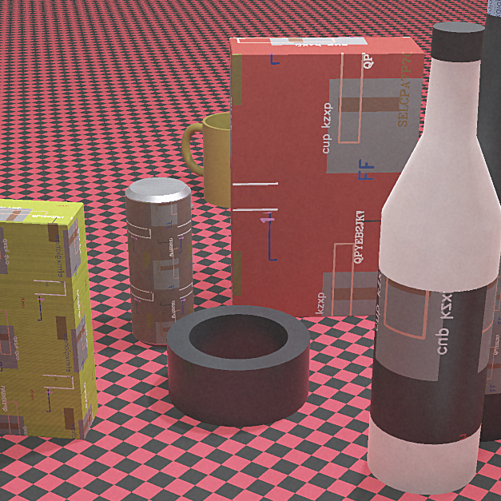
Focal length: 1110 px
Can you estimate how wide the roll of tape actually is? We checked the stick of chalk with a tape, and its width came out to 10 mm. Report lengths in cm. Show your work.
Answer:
Depth ≈ 82.8 cm
Endpoints: (168, 366), (308, 366)
Span in the image = 308 − 168 = 140 px
Actual span = depth × span in the image ÷ focal length = 82.8 × 140 ÷ 1110 = 10.4 cm
